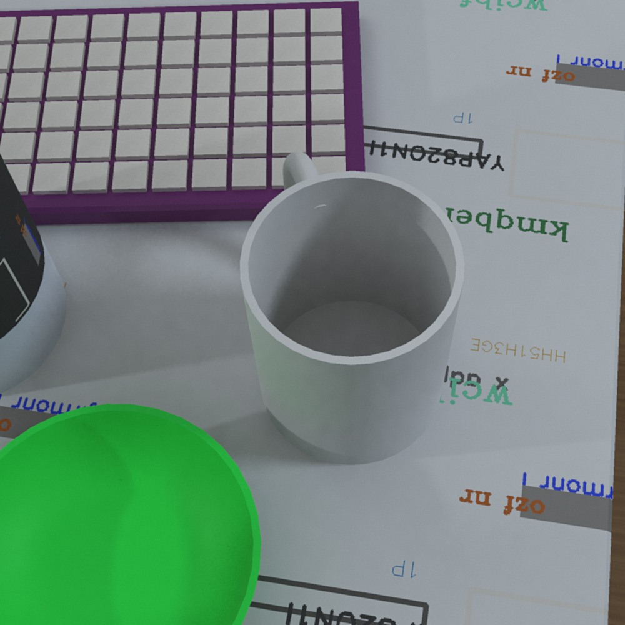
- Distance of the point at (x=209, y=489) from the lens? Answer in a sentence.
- The point at (x=209, y=489) is at a depth of 426 millimetres.
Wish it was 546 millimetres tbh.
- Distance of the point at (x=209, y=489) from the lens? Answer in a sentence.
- The range from the camera to the point at (x=209, y=489) is 426 millimetres.
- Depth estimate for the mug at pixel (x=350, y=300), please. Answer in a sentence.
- The mug at pixel (x=350, y=300) has a depth from the camera of 477 millimetres.
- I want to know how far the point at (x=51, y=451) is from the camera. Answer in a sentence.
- The depth of the point at (x=51, y=451) is 431 millimetres.
